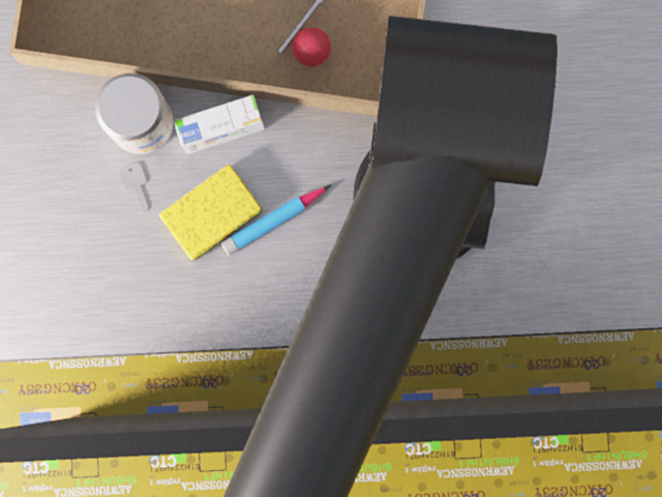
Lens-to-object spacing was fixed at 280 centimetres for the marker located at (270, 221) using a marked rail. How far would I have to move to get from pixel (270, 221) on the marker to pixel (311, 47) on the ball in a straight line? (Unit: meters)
0.24 m.
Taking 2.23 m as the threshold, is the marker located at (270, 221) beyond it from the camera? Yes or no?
Yes.
